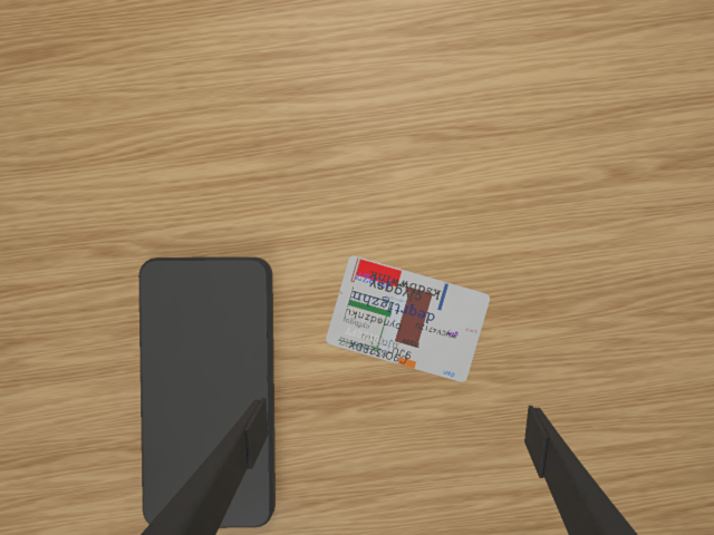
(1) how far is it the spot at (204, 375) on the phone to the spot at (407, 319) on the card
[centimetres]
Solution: Around 12.1 centimetres
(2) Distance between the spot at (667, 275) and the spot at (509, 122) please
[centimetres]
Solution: Around 13 centimetres
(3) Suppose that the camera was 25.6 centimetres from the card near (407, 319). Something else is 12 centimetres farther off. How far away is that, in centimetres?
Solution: 37.6 centimetres
